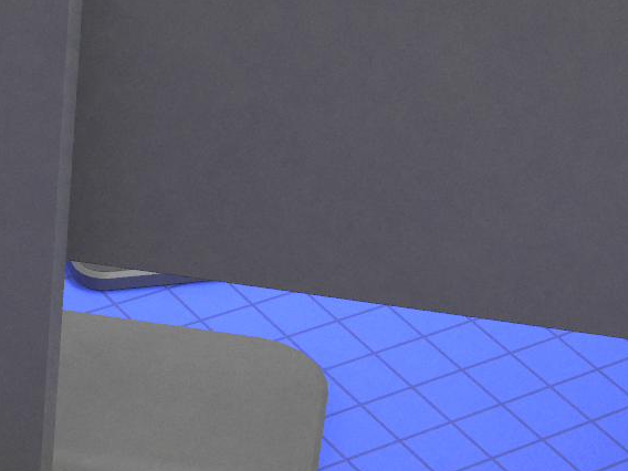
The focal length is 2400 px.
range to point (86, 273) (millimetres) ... 856
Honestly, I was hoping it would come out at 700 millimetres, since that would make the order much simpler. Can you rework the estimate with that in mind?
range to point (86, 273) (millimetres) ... 856
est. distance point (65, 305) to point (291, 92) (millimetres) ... 202
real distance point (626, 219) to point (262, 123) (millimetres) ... 108
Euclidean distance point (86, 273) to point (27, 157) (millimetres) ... 194
